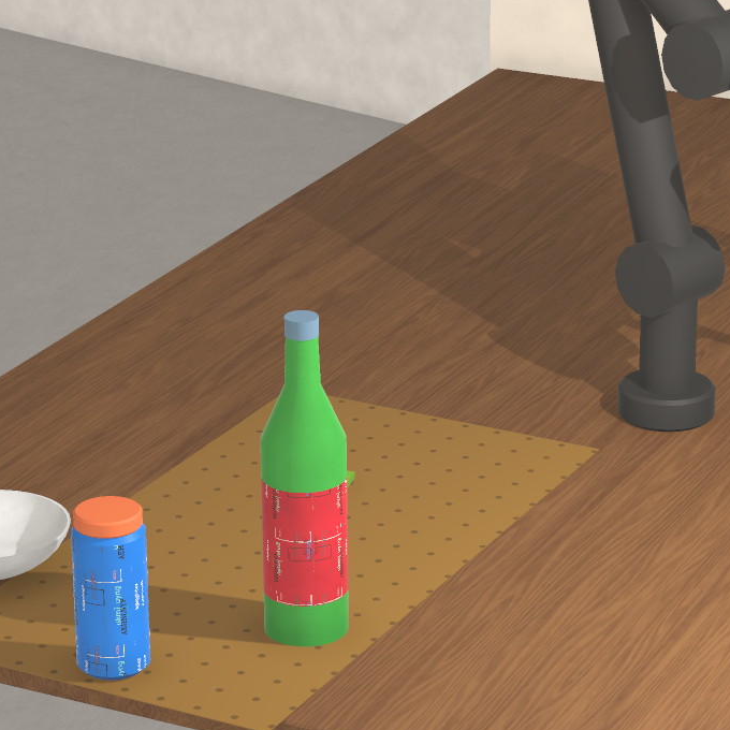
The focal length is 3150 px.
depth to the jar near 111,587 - 2.72 meters.
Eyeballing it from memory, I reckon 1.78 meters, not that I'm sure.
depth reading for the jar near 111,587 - 2.72 meters.
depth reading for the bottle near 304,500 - 2.76 meters.
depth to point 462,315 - 3.59 meters.
